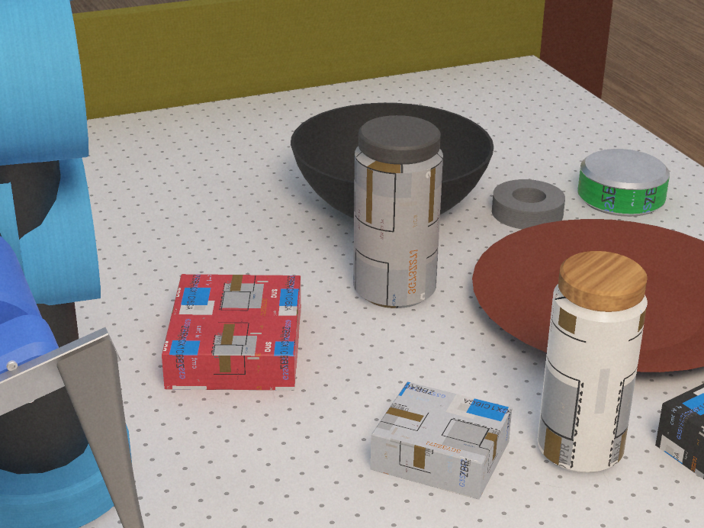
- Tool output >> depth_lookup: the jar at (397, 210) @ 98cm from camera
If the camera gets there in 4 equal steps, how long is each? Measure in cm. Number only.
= 24.5
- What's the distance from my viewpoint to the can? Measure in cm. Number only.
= 116.8
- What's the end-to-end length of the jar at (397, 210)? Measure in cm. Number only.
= 15.6
